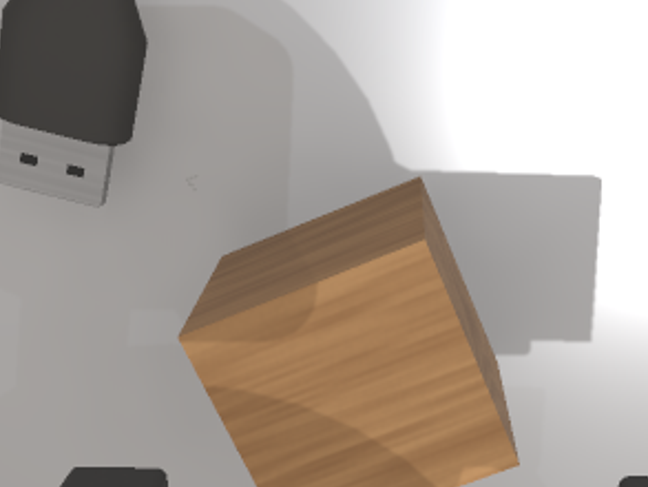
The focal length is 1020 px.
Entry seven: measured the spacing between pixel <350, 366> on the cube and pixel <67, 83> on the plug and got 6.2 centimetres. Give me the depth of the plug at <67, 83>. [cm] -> 16.1 centimetres.
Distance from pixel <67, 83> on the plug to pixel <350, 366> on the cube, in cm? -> I get 6.2 centimetres.
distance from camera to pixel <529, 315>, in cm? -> The depth is 17.8 centimetres.
